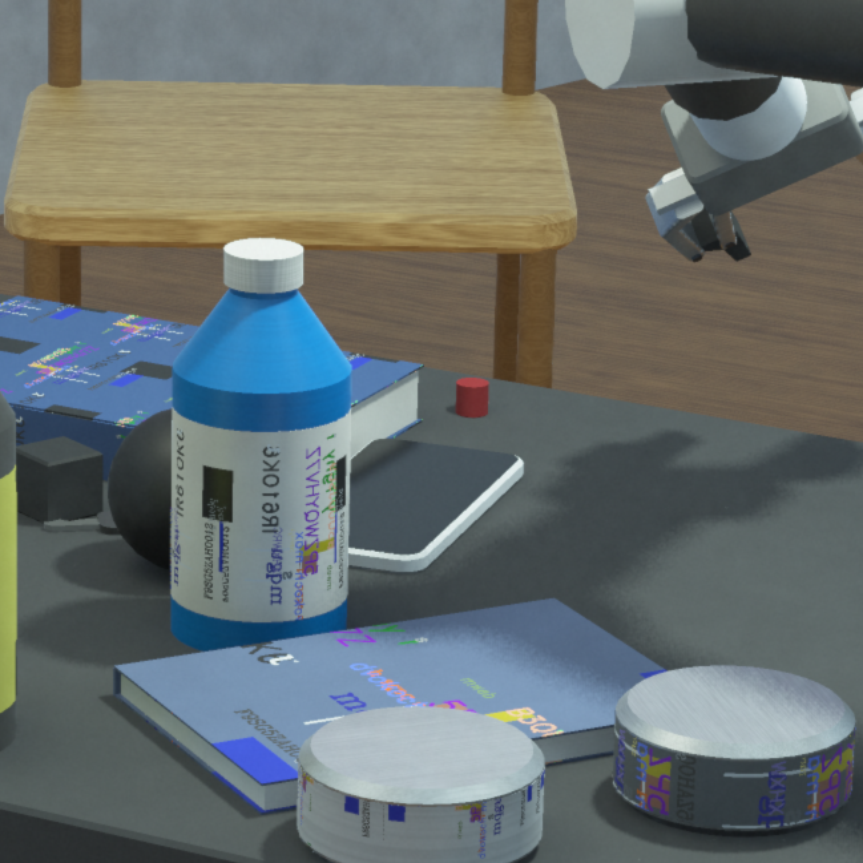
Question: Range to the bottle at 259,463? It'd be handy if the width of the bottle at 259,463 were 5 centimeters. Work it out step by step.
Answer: True span ≈ 6.8 cm
Edges: (171, 444), (350, 445)
Span in pixels = sqrt((350 - 171)^2 + (445 - 444)^2) = 179 px
Focal length ≈ 4740 px
Depth = focal length * true span / span in pixels = 4740 * 6.8 / 179 = 180.1 cm
